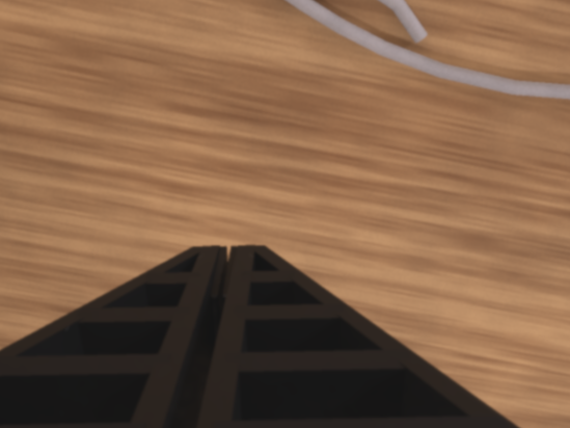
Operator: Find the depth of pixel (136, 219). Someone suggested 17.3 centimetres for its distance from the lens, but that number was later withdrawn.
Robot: 22.6 centimetres
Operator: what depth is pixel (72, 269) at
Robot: 23.7 centimetres
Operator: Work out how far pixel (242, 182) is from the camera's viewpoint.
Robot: 21.8 centimetres
